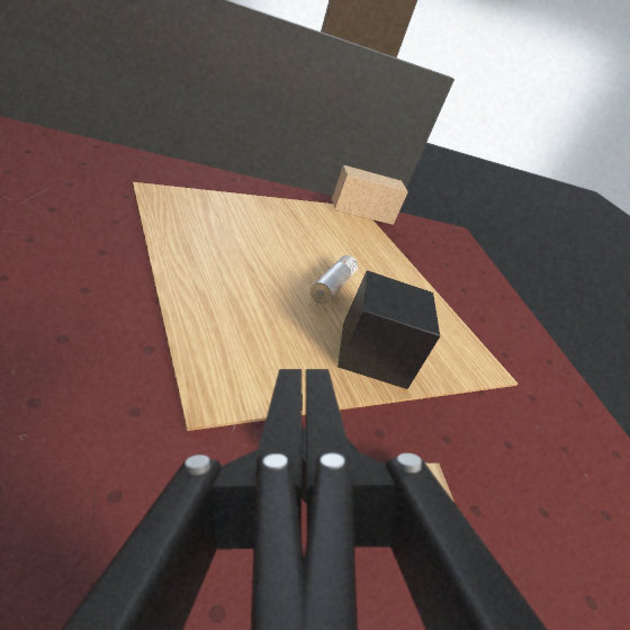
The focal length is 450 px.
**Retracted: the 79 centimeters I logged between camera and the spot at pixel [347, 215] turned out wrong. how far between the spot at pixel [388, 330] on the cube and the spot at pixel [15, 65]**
78 centimeters.

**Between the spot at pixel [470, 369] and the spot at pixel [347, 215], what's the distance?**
27 centimeters.

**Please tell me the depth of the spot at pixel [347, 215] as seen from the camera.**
58 centimeters.

